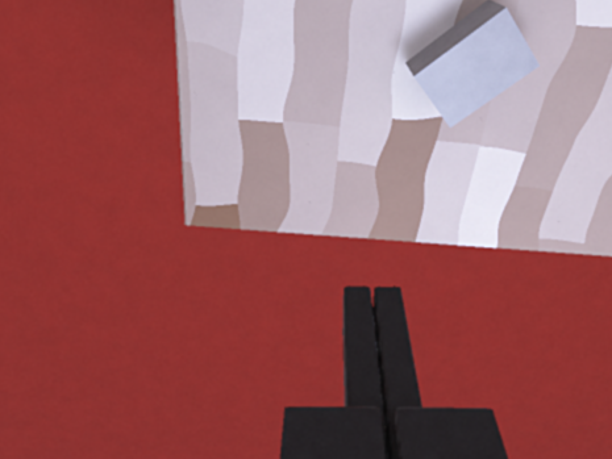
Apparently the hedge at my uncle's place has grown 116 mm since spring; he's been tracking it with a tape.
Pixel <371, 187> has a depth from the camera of 490 mm.
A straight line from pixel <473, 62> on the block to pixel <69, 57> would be 1203 mm long.
